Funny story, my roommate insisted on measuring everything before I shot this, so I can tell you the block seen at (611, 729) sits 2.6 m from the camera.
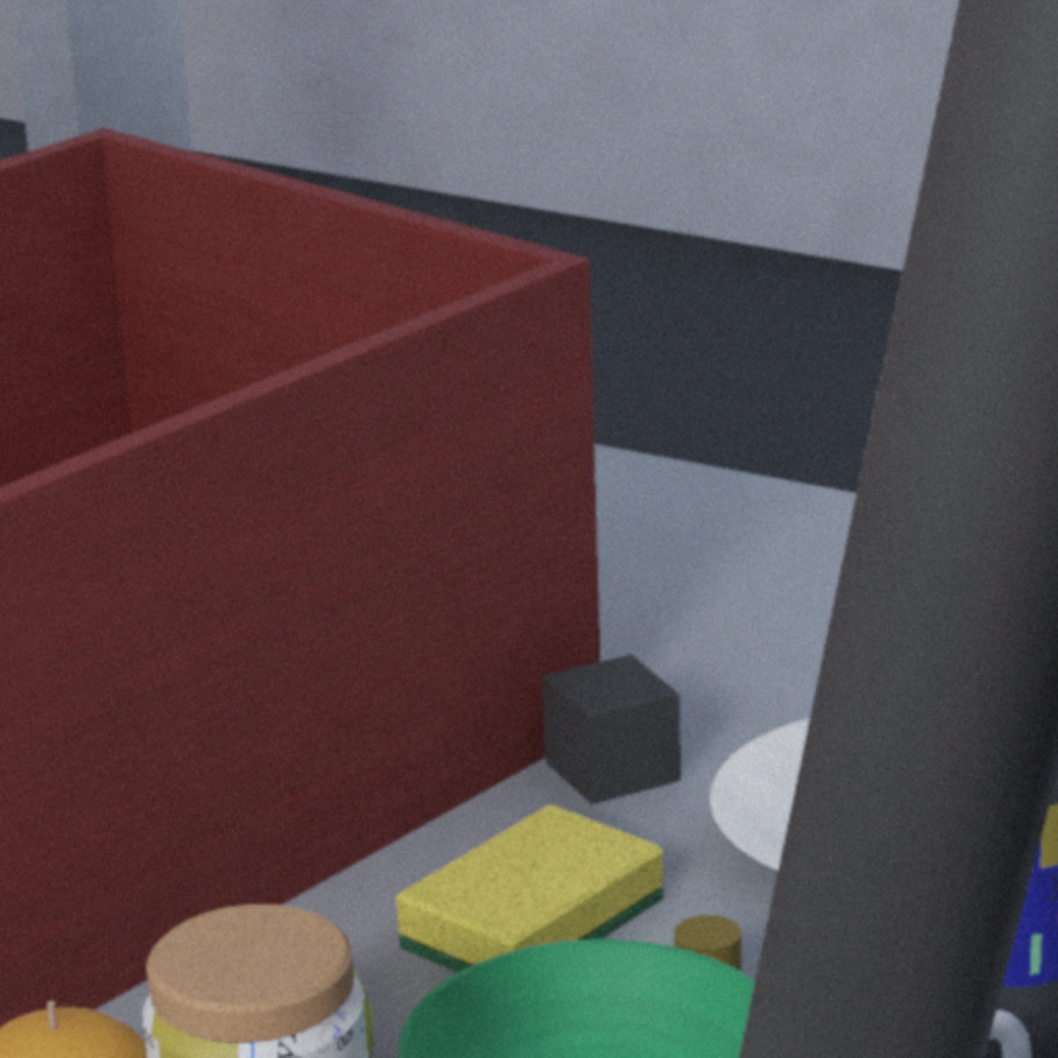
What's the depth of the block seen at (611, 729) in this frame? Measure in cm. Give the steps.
Depth ~ 260.0 cm (from the question)
There's nothing to calculate: the depth is 260.0 cm.
